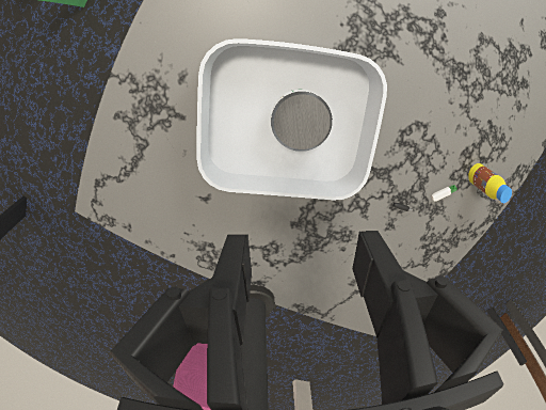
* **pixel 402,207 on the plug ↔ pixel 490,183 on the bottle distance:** 17 cm
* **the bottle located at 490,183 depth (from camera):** 38 cm
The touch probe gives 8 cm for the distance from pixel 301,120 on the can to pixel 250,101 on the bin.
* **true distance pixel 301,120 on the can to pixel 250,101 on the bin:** 8 cm
